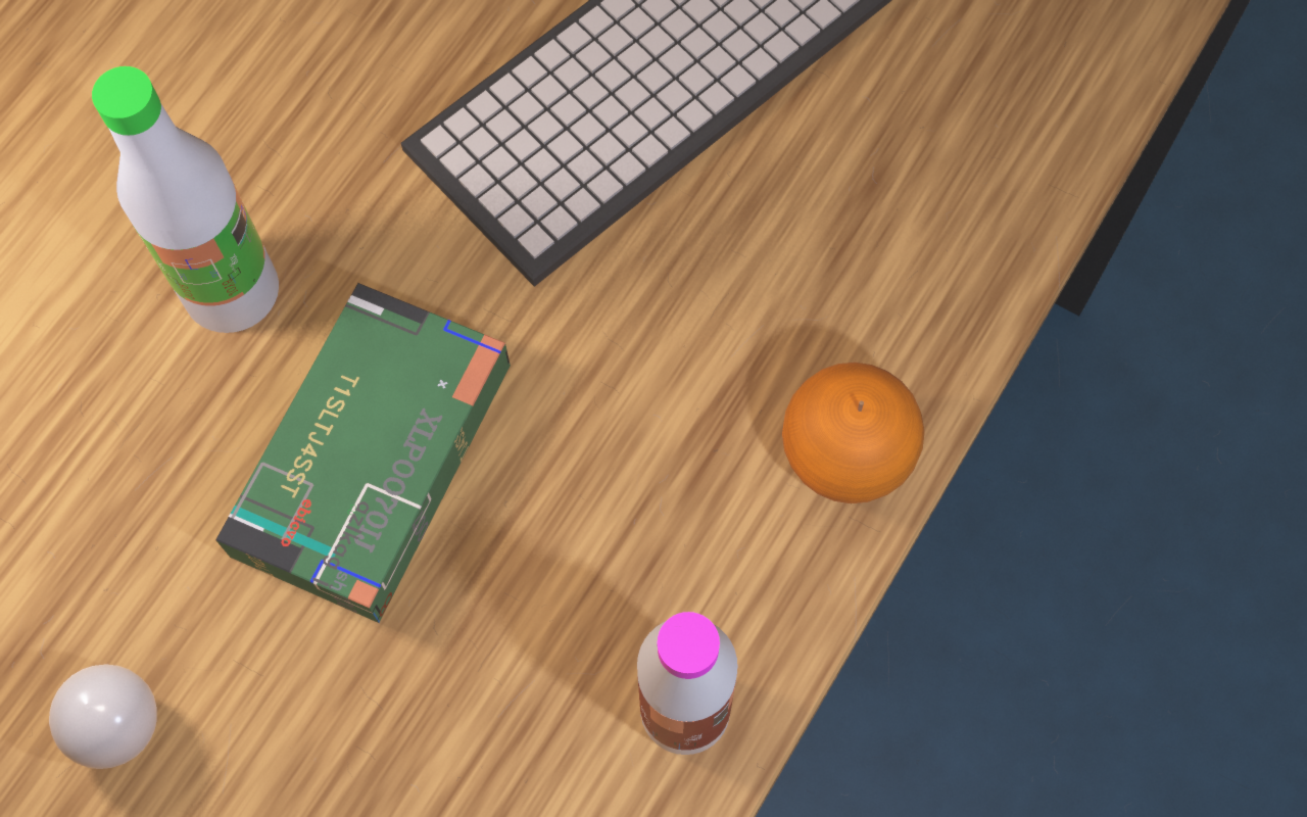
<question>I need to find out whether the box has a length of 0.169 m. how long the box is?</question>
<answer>0.18 m</answer>
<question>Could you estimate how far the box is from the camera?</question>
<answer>1.003 m</answer>
